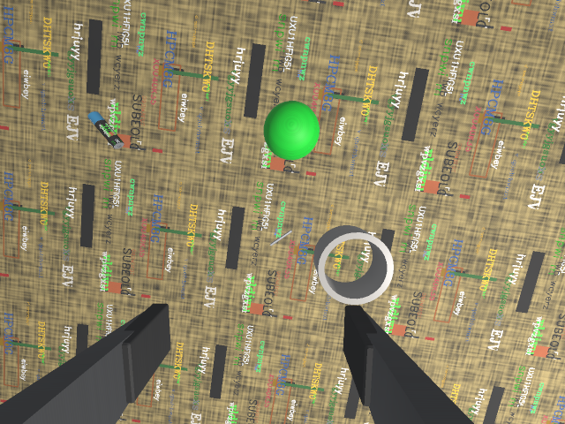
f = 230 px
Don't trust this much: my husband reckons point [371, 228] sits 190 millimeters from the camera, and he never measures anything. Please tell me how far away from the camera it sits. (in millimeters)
321 millimeters.
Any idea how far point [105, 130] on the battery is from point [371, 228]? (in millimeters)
378 millimeters.
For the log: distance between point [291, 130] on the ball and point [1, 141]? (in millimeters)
405 millimeters.
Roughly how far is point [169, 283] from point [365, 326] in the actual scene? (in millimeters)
333 millimeters.
